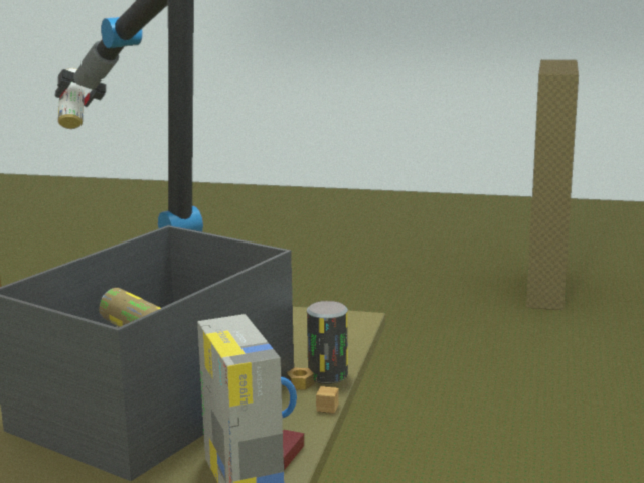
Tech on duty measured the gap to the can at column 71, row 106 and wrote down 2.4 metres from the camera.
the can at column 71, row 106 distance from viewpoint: 2.4 metres
